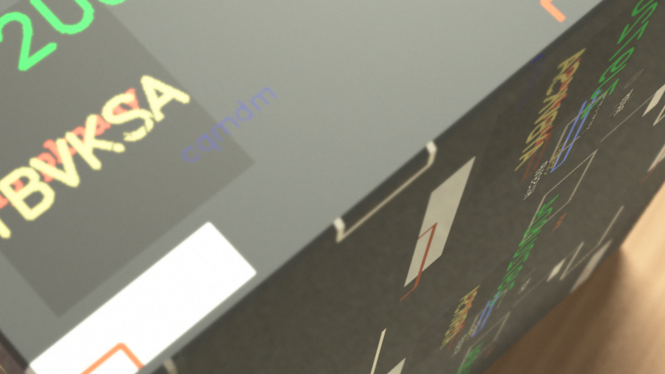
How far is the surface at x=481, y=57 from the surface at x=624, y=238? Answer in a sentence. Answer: As the crow flies, the surface at x=481, y=57 to the surface at x=624, y=238 is 227 mm.
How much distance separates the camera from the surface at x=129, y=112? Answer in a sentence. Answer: The camera sees the surface at x=129, y=112 at a depth of 144 mm.
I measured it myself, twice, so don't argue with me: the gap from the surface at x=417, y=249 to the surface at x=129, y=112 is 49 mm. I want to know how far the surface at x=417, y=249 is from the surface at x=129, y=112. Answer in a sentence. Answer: The vector from the surface at x=417, y=249 to the surface at x=129, y=112 has a length of 49 mm.
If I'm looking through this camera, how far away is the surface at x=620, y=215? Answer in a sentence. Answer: The z-distance from the camera to the surface at x=620, y=215 is 315 mm.
